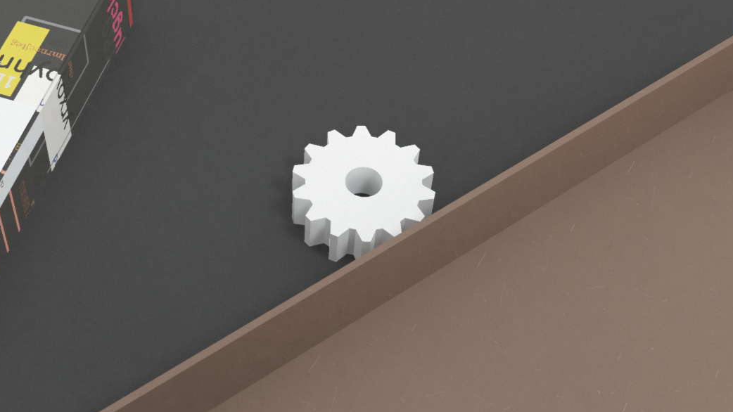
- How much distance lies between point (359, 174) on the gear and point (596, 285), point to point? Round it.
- 3 in.
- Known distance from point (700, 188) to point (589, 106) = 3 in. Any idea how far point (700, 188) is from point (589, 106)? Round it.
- 3 in.
